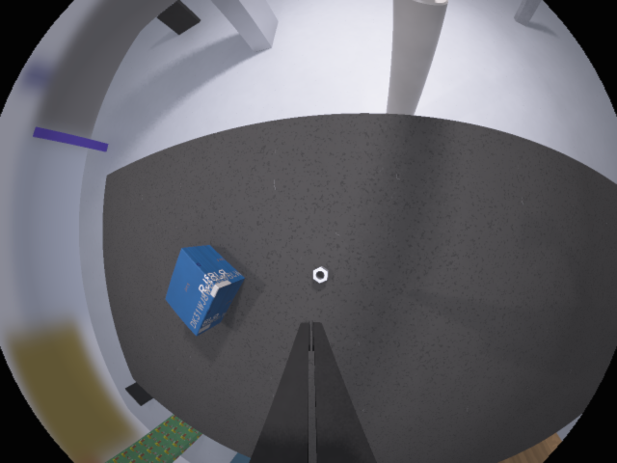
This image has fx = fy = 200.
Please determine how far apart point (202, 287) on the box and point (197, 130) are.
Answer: 121.3 cm
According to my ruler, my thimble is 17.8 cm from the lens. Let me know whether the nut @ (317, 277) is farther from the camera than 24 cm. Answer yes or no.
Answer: no
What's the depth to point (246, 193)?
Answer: 21 cm
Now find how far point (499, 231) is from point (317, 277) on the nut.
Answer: 19 cm
